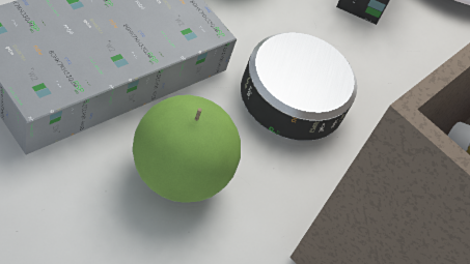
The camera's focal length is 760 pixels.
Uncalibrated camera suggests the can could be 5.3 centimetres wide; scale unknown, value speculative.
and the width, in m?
For the can, the width is 0.082 meters.
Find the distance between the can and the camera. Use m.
Along the camera's viewing axis, the can is 0.554 meters out.
